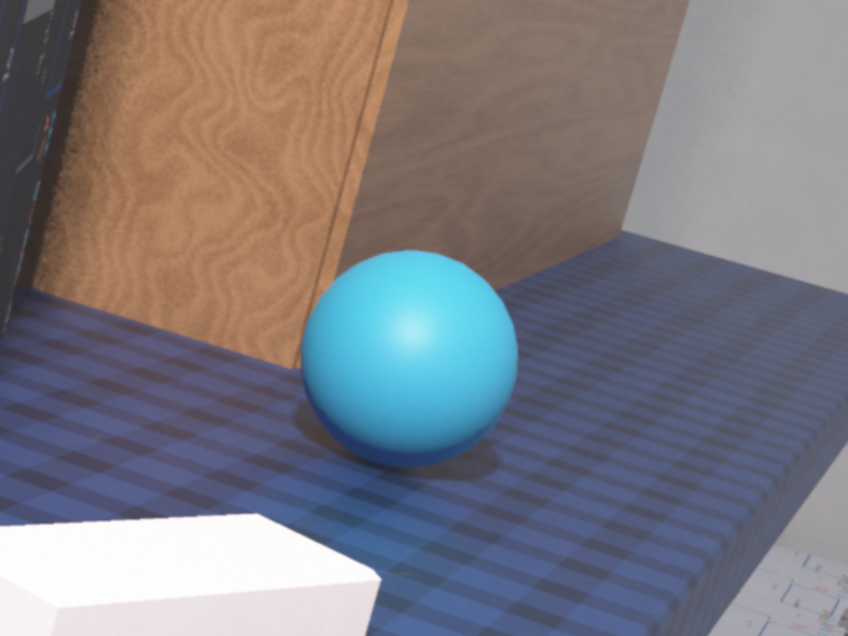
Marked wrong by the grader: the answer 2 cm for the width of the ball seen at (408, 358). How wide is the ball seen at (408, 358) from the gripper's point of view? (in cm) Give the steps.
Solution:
Depth ≈ 50.0 cm
Opposite edges: (331, 435), (484, 282)
Span in the image = √((484 − 331)² + (435 − 282)²) = 216 px
Focal length ≈ 2400 px
Physical span = depth × span in the image ÷ focal length = 50.0 × 216 ÷ 2400 = 4.5 cm
